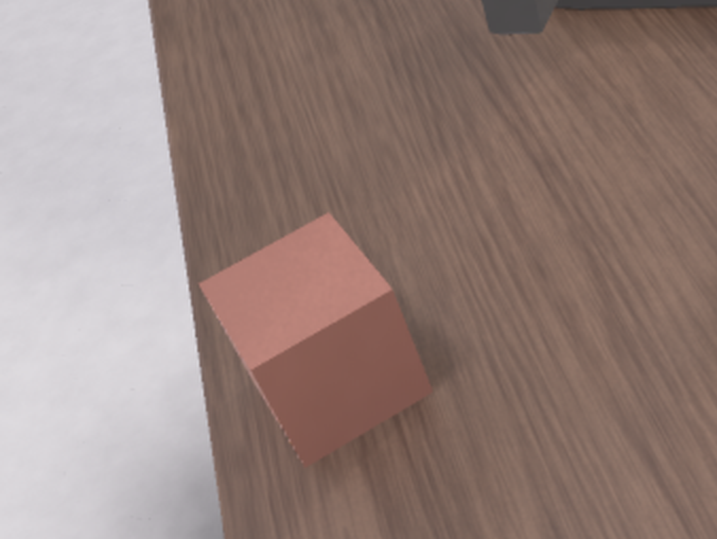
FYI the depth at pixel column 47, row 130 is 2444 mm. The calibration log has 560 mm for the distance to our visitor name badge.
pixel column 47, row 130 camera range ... 2444 mm
